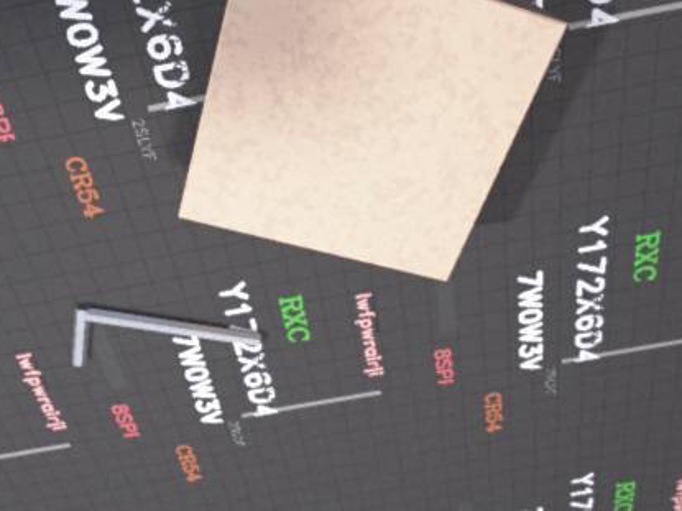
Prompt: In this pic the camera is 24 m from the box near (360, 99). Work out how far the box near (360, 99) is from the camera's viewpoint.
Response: About 23.5 centimeters, going by the photo. Is 24 m a typo?

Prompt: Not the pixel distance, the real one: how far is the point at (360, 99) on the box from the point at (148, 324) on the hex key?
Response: 14.6 centimeters

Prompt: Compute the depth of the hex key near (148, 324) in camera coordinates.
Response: 31.3 centimeters

